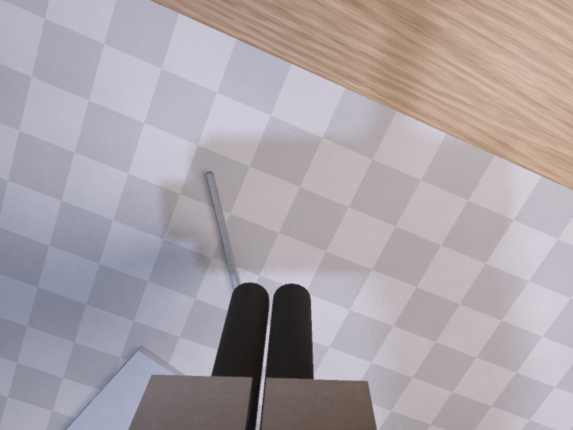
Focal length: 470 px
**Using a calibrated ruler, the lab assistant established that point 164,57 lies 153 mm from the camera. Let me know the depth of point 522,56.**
approx. 155 mm

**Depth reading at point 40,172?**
approx. 167 mm

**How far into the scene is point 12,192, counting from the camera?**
approx. 169 mm

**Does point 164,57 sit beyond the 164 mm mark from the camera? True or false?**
false

